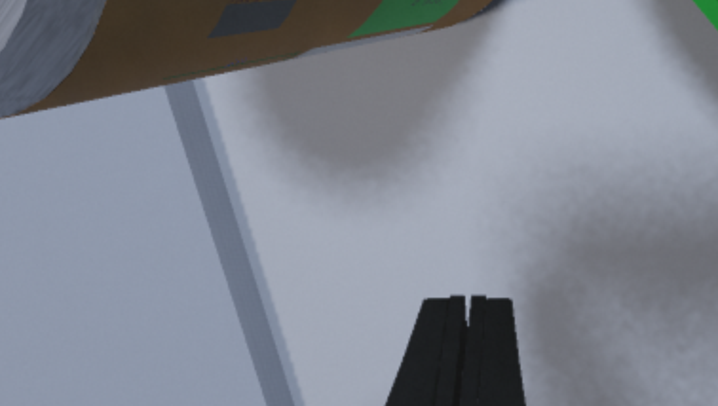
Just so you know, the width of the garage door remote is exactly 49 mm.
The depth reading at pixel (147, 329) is 290 mm.
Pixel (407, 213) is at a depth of 215 mm.
